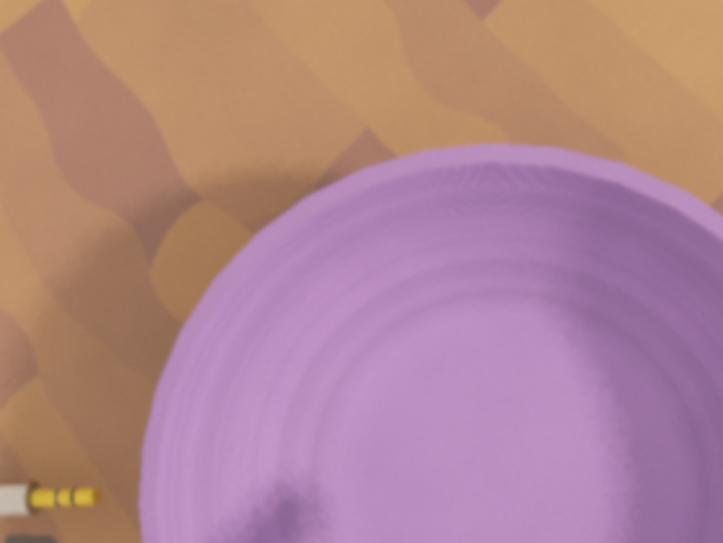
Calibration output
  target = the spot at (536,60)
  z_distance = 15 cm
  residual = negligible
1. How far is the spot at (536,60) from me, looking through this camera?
15 cm from the camera.
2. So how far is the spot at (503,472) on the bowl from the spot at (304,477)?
It comes to 2.8 cm.
